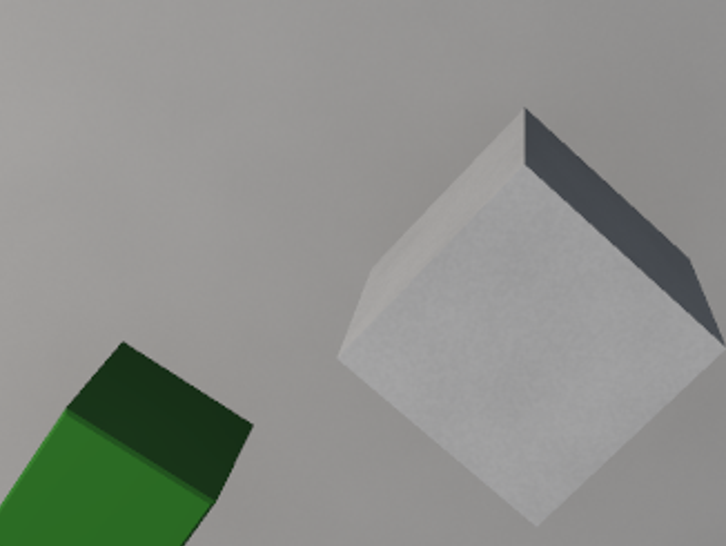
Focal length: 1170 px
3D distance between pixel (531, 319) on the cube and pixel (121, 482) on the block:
73 mm
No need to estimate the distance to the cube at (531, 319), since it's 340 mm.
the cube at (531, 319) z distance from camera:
340 mm
